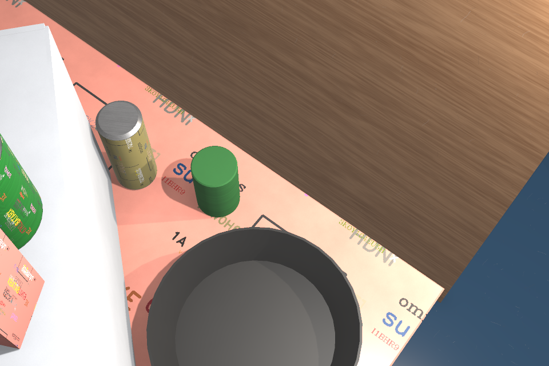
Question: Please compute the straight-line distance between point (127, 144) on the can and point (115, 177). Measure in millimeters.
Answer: About 125 mm

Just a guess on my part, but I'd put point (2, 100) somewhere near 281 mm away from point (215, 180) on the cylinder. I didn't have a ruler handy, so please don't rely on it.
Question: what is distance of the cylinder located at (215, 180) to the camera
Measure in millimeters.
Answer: About 838 mm

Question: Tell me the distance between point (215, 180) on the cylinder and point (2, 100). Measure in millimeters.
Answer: About 274 mm

